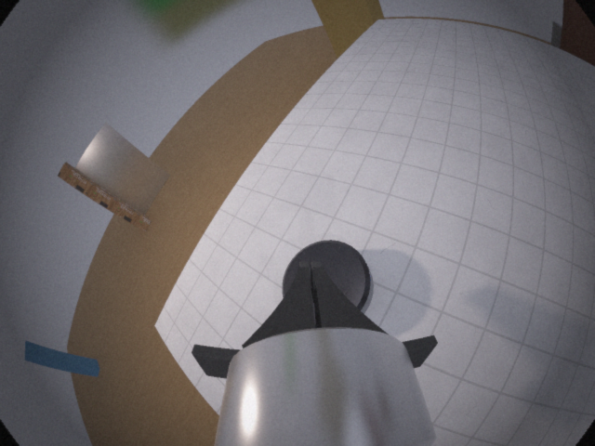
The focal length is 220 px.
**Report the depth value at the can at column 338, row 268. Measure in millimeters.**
190 mm

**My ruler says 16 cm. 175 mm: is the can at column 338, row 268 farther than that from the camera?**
nope

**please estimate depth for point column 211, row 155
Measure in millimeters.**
1844 mm

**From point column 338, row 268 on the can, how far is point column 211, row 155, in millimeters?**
1977 mm

